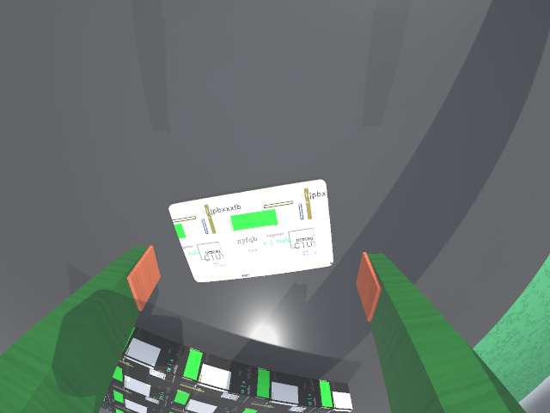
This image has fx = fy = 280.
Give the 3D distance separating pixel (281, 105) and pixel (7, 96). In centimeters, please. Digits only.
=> 18.8
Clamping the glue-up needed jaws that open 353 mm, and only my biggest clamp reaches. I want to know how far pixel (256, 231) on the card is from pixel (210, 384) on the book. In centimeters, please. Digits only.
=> 12.6
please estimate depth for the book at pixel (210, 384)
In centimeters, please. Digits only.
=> 17.2
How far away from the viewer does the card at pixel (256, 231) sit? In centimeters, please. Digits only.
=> 15
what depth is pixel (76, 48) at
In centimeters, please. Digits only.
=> 10.7
